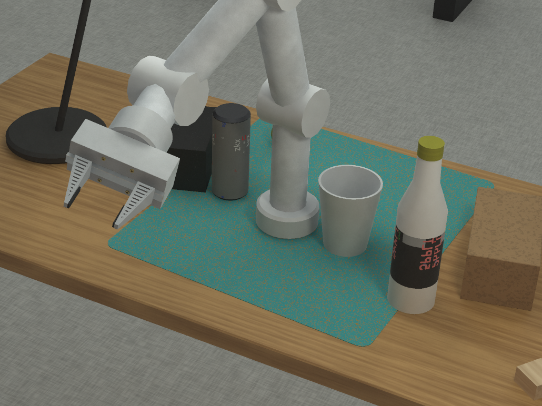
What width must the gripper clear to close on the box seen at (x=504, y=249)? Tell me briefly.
That'd be about 0.3 ft.
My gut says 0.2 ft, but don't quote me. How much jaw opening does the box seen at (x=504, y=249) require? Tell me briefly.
My estimate is 0.3 ft.
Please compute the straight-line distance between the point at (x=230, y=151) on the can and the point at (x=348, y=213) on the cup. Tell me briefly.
Close to 0.7 ft.
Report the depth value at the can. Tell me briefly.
Maybe 5.1 ft.
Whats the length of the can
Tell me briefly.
0.5 ft end to end.
